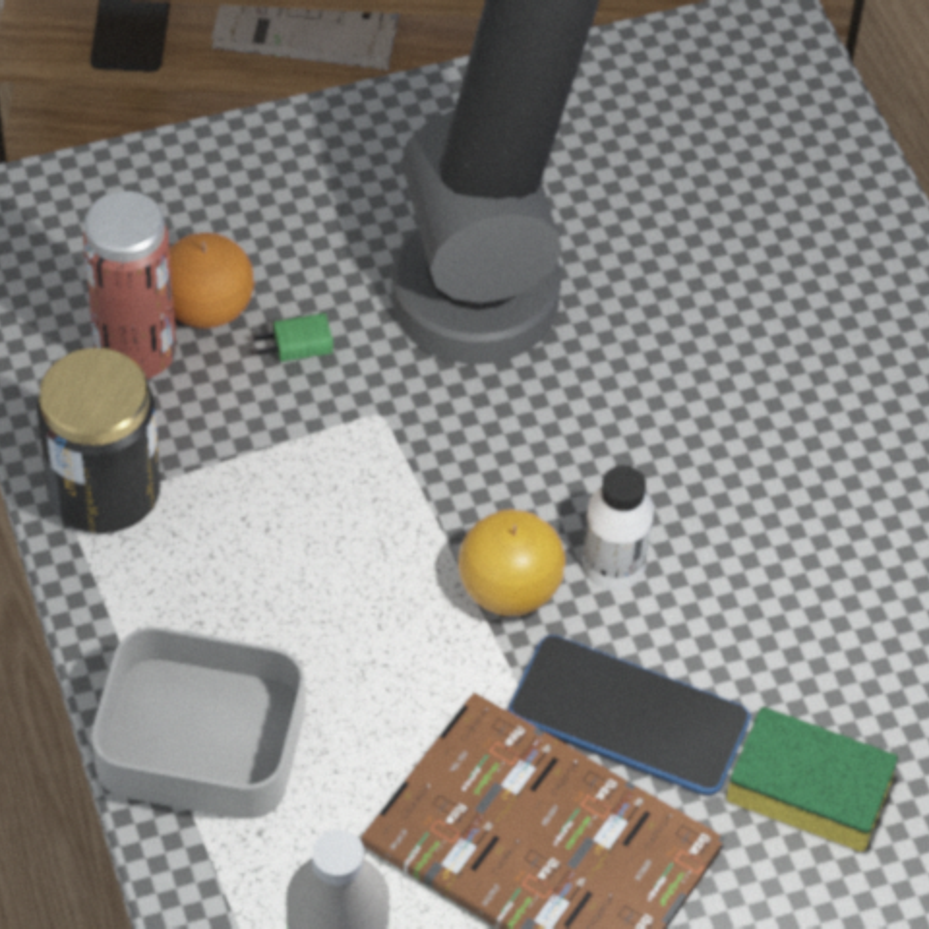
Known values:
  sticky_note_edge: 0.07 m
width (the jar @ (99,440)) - 0.08 m
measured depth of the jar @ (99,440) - 2.08 m
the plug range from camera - 2.25 m
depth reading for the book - 2.02 m
